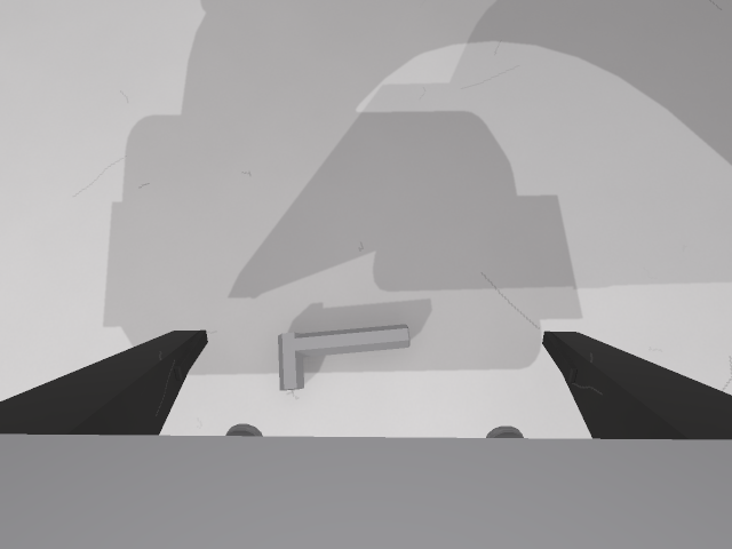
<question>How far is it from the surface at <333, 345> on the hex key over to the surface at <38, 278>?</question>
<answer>Approx. 93 mm.</answer>
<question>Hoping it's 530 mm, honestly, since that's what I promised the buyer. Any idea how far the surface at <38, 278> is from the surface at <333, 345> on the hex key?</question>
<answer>Approx. 93 mm.</answer>
